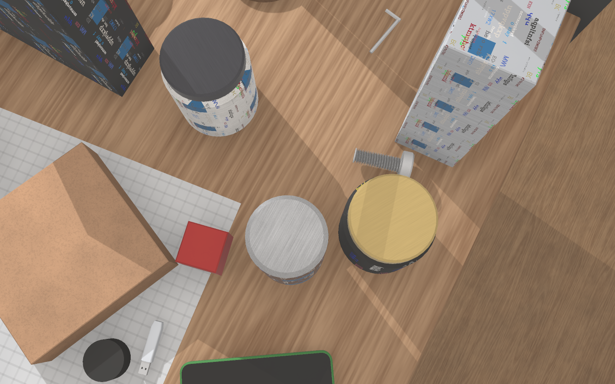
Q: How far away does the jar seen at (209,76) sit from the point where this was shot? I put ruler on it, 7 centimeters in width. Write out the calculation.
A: Physical size: about 7.0 cm (your figure)
Edge pixels: (173, 99), (248, 53)
Apparent size = sqrt((248 - 173)^2 + (99 - 53)^2) = 88 px
Focal length: about 580 px
Distance from the camera = focal length * physical size / apparent size = 580 * 7.0 / 88 = 46.1 cm
